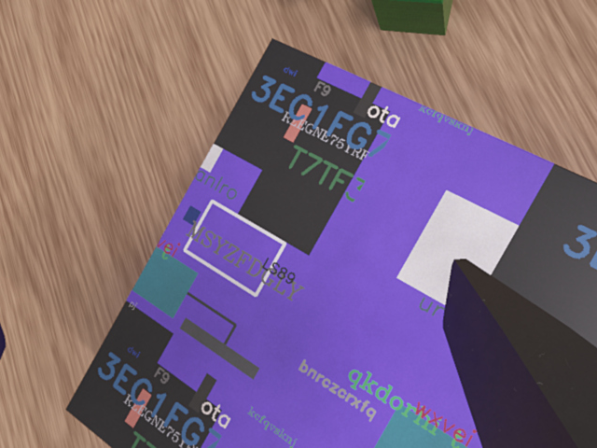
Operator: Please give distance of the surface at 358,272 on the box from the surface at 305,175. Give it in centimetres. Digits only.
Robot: 5.2
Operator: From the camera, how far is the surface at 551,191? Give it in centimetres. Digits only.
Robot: 24.1
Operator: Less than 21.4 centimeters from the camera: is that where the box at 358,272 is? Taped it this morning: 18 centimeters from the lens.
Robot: Yes
